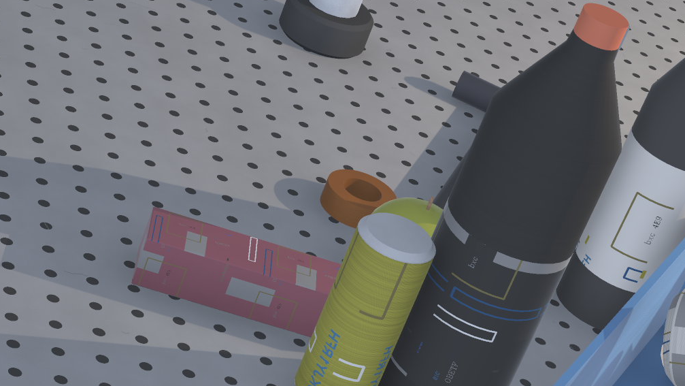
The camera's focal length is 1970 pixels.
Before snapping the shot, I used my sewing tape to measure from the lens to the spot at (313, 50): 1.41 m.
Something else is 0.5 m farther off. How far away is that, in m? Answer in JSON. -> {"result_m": 1.91}
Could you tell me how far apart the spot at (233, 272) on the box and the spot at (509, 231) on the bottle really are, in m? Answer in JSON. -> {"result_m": 0.17}
